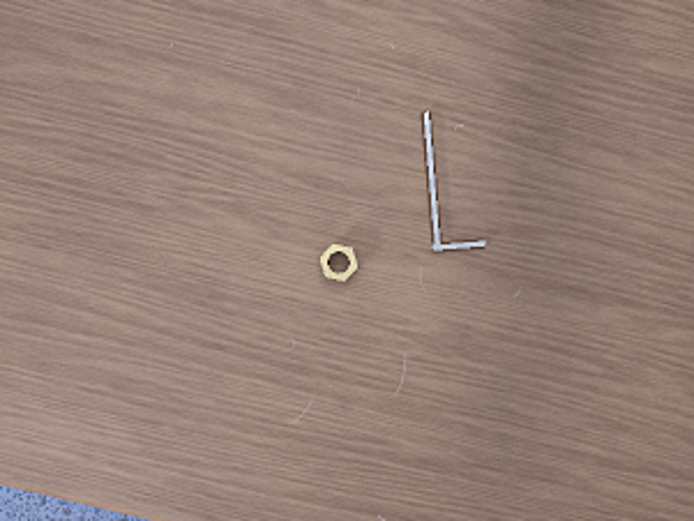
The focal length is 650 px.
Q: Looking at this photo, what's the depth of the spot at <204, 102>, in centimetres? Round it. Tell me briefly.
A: Roughly 38 cm.
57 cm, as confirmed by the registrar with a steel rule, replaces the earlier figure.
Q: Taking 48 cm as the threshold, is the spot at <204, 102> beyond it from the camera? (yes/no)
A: Yes
